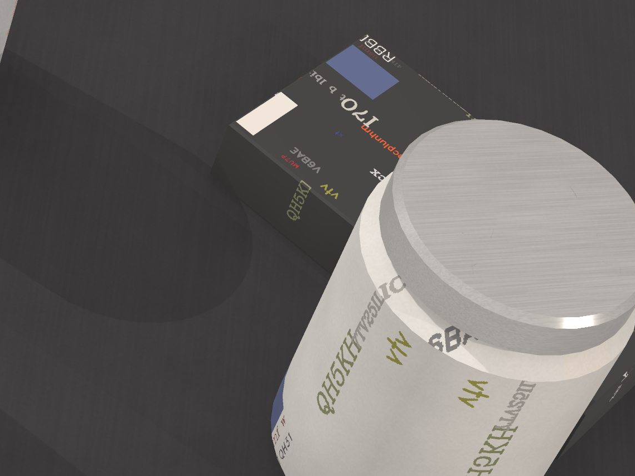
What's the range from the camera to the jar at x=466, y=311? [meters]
approximately 0.572 m
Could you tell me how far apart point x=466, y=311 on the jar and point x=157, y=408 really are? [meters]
approximately 0.123 m
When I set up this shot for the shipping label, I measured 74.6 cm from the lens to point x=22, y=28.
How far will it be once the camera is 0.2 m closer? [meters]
0.546 m
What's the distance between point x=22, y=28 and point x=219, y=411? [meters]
approximately 0.162 m
